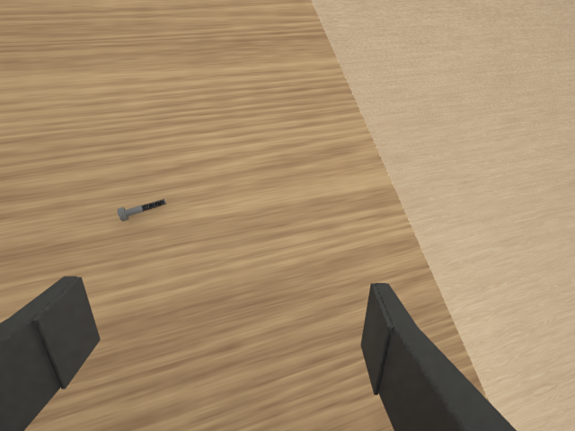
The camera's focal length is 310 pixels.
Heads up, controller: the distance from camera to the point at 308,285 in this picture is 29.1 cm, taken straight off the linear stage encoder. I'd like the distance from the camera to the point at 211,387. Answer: 24.7 cm
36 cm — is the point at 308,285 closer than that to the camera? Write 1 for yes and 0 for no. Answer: 1
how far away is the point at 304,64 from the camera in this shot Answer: 40.5 cm
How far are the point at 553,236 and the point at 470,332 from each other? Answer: 77.7 cm
